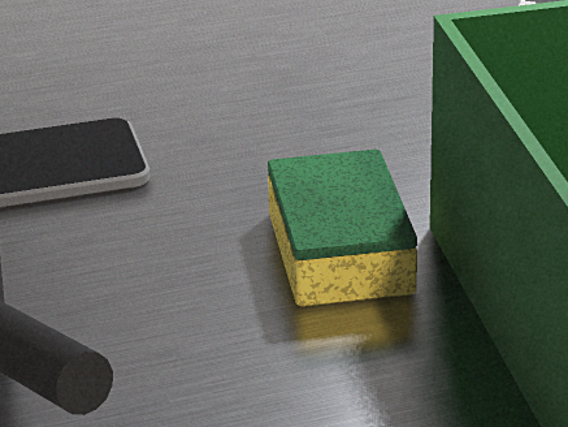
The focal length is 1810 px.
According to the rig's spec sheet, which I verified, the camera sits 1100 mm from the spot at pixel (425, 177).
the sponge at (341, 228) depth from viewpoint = 980 mm
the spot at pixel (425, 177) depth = 1100 mm
